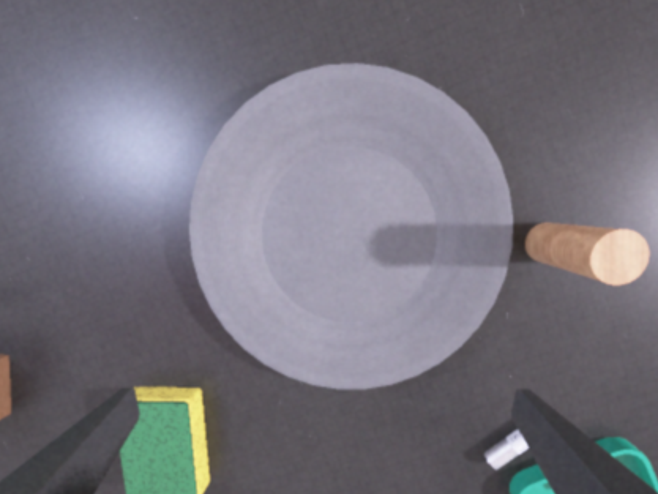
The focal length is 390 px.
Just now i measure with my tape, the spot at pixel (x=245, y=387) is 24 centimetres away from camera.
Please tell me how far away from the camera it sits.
24 centimetres
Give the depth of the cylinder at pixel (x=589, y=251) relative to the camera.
15.3 centimetres
